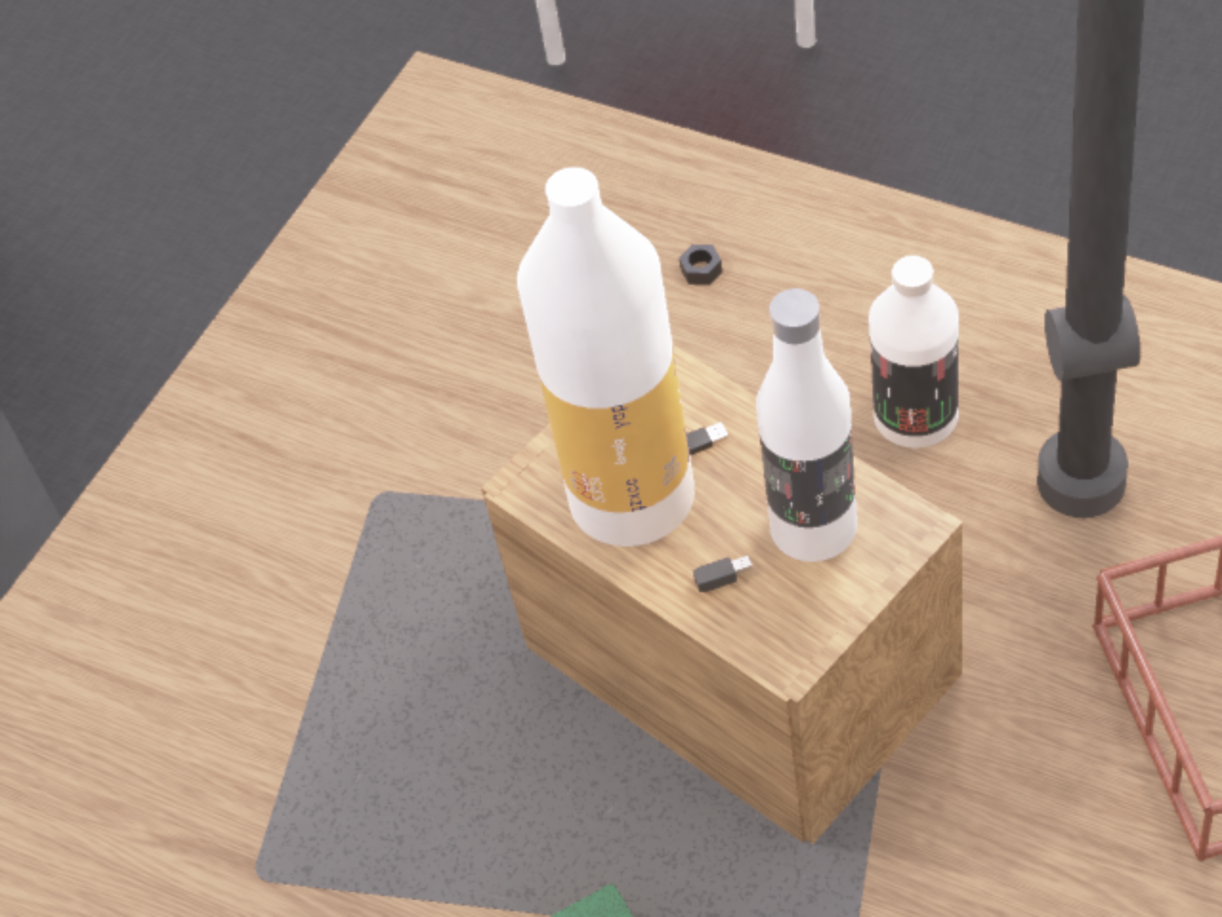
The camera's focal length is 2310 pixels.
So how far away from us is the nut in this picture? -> 6.5 feet
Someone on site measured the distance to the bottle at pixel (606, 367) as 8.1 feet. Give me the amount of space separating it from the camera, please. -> 8.1 feet
